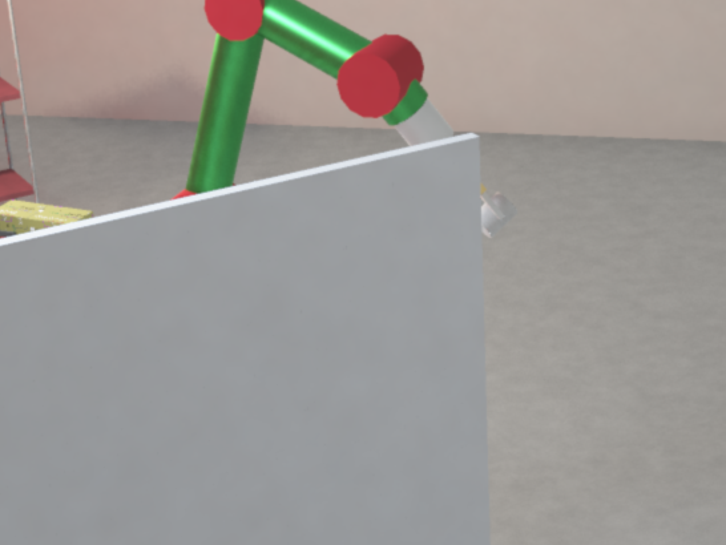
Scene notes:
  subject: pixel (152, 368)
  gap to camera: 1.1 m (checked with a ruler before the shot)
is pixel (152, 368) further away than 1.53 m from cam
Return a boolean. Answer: false
